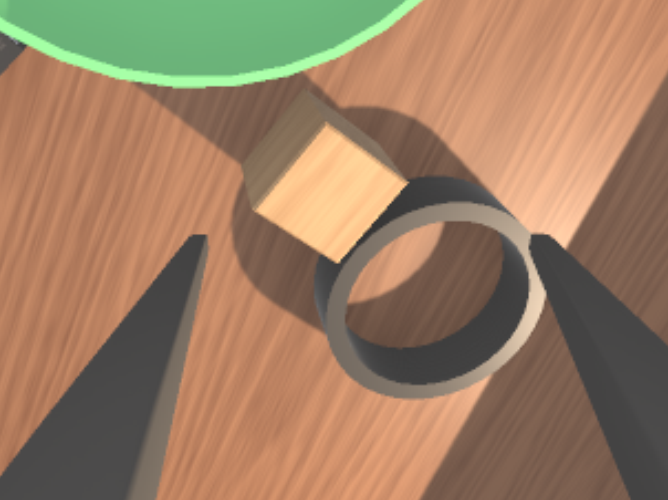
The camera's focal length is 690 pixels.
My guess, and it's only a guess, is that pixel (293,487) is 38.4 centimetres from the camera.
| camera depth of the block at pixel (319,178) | 22.2 centimetres |
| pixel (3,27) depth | 16.7 centimetres |
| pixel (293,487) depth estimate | 34.3 centimetres |
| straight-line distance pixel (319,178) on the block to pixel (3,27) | 10.2 centimetres |
